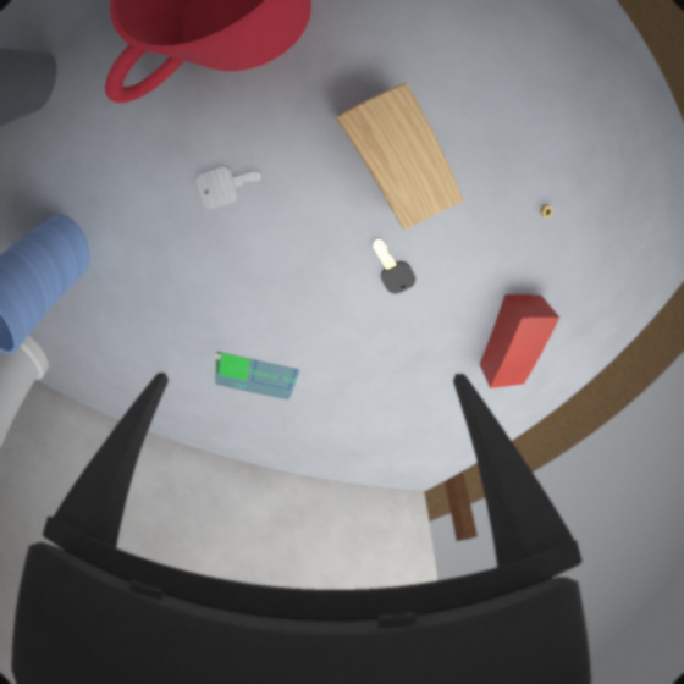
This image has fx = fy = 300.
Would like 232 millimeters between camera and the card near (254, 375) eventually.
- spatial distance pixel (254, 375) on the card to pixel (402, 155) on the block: 244 millimeters
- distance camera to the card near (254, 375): 295 millimeters
